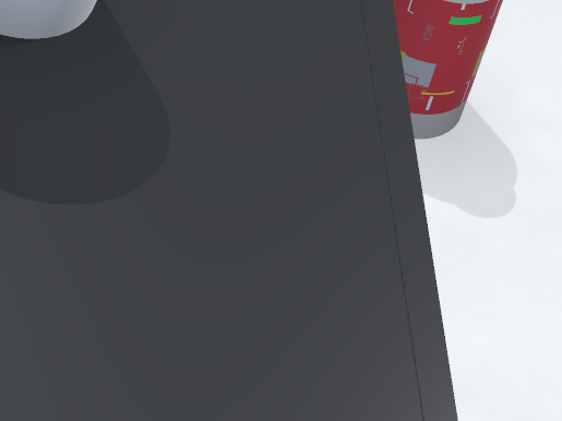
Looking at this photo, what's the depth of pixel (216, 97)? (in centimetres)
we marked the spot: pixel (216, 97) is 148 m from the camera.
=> That 148 m doesn't fit this picture. I'd estimate 148 centimetres.
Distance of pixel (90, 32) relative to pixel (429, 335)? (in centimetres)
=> 17 centimetres.
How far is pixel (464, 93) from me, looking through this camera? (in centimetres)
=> 190 centimetres.
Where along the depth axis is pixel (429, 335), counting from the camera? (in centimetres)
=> 142 centimetres.
